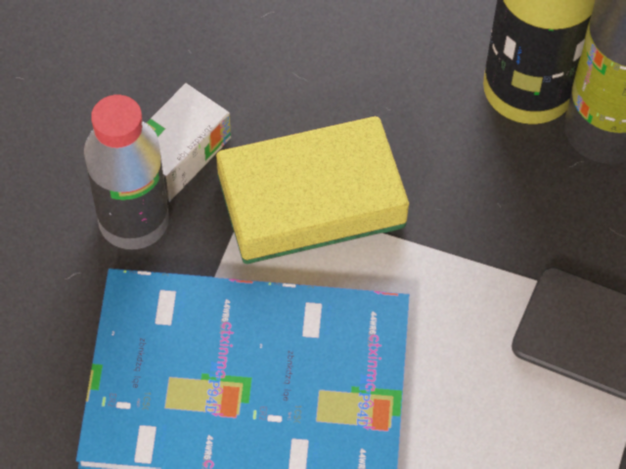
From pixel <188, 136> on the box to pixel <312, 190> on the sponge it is 9 centimeters.
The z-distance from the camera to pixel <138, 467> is 105 centimeters.
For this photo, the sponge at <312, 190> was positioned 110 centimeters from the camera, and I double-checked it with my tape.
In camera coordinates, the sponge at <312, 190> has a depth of 110 centimeters.
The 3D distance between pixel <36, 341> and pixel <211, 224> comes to 14 centimeters.
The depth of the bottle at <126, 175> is 103 centimeters.
